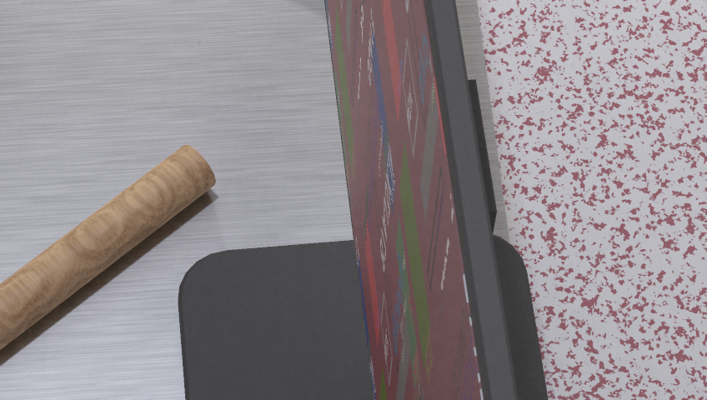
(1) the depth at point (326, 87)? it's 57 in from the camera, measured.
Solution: 57 in.
